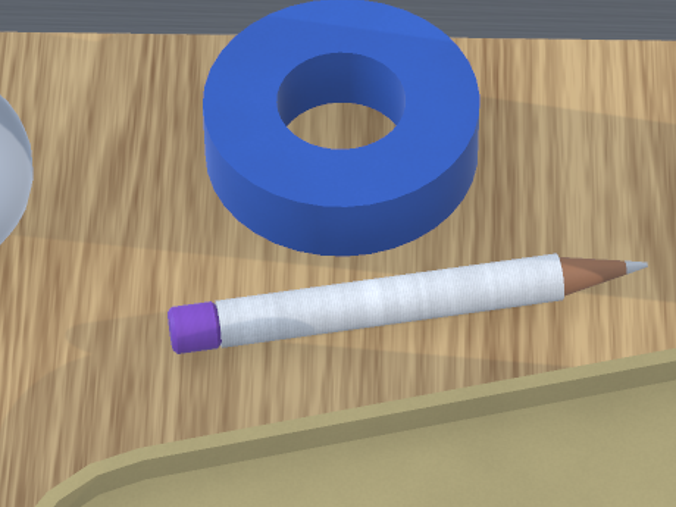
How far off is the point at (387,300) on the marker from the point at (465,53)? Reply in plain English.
Around 9.2 centimetres.
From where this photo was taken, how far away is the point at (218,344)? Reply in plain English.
Roughly 87.2 centimetres.
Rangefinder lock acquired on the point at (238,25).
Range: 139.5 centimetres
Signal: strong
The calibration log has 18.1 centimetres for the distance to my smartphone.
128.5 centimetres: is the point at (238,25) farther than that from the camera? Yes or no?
yes
